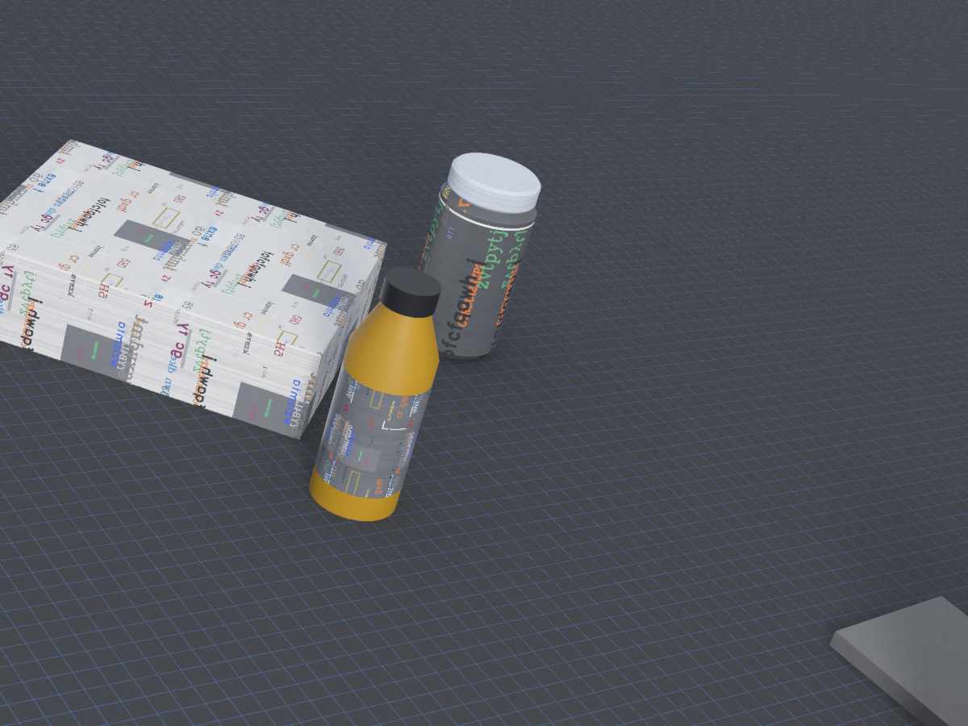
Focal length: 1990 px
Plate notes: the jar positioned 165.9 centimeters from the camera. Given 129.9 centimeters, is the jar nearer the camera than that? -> No.
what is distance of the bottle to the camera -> The depth is 141.1 centimeters.
